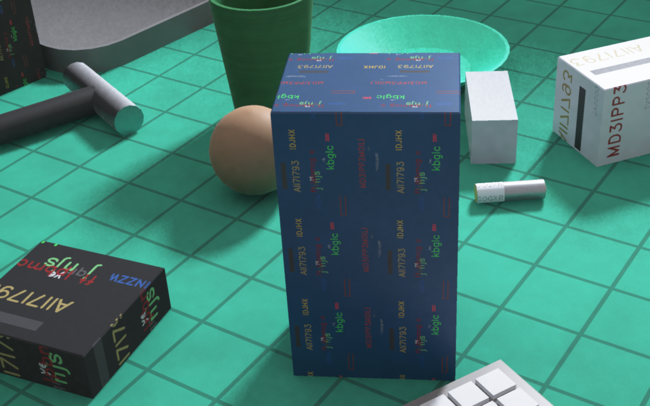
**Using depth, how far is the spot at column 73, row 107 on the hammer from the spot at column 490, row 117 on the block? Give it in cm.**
Approximately 35.2 centimetres

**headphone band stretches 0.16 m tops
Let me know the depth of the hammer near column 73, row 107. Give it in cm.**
Approximately 89.7 centimetres

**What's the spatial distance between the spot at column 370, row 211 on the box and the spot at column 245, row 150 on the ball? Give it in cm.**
Approximately 21.8 centimetres

